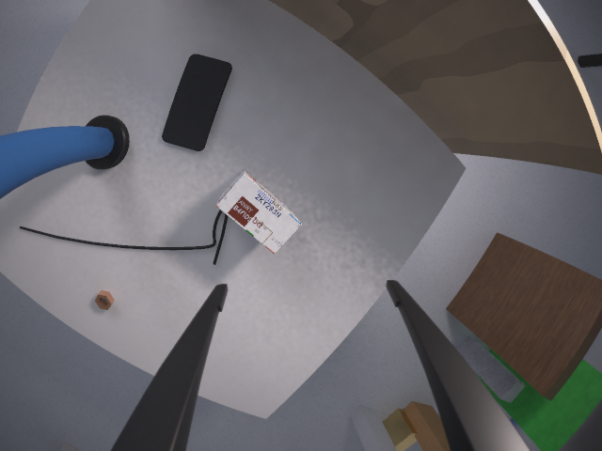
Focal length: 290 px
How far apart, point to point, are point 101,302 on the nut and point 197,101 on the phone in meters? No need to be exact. 0.41
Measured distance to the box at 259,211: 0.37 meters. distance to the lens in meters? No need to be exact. 0.37
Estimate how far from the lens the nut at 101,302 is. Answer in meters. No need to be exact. 0.44
